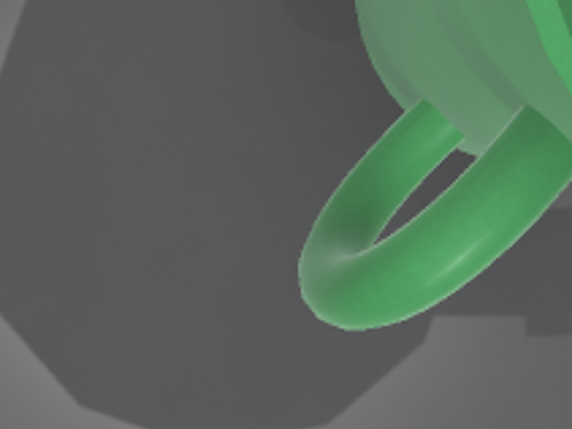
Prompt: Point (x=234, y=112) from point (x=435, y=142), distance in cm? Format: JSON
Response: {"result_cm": 4.3}

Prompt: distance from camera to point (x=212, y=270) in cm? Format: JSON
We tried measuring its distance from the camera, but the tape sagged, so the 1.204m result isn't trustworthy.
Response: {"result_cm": 24.6}

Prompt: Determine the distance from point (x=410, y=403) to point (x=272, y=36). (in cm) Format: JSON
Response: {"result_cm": 7.4}

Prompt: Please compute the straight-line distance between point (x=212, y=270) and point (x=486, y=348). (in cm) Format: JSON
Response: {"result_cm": 5.3}

